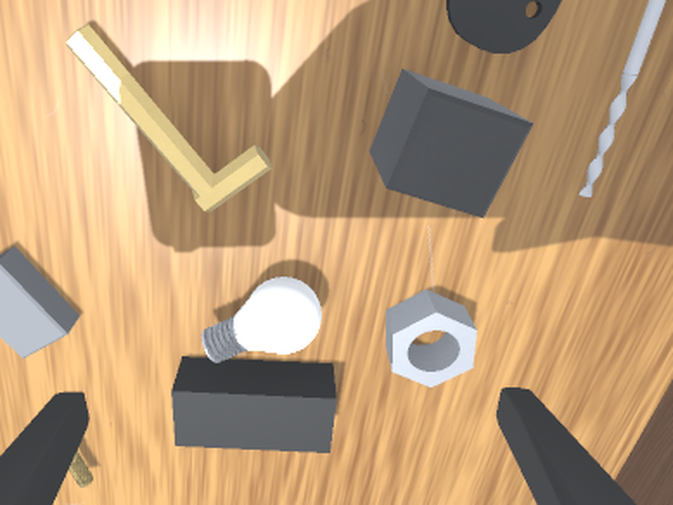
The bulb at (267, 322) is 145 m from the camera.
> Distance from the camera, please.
It looks closer to 145 mm, so I'd double-check that 145 m.
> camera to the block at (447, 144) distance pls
Depth: 114 mm.
